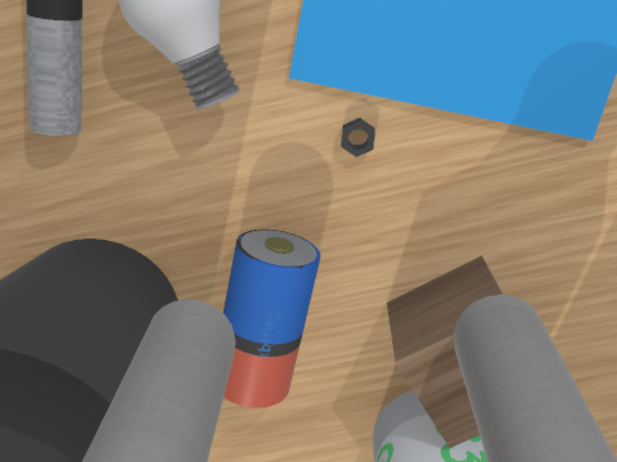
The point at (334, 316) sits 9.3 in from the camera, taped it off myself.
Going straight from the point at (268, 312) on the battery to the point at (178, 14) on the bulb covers 3.4 in.
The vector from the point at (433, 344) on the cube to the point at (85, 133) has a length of 4.8 in.
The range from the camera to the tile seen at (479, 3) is 7.6 in.
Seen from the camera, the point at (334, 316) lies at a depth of 9.3 in.
